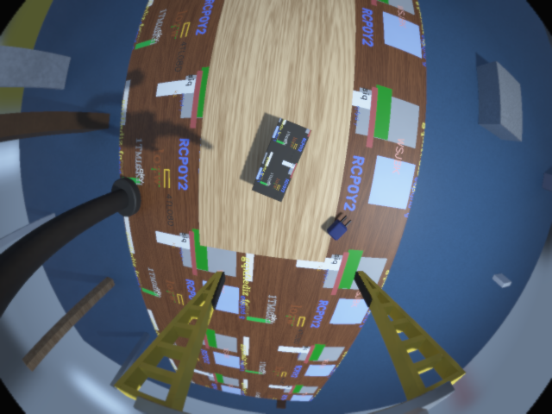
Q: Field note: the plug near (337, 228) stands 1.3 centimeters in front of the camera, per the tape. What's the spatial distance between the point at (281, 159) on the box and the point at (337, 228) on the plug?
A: Roughly 16 centimeters.
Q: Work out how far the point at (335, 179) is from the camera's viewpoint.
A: Roughly 34 centimeters.
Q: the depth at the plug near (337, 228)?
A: 1.3 centimeters can't be right. It looks like about 35 centimeters.
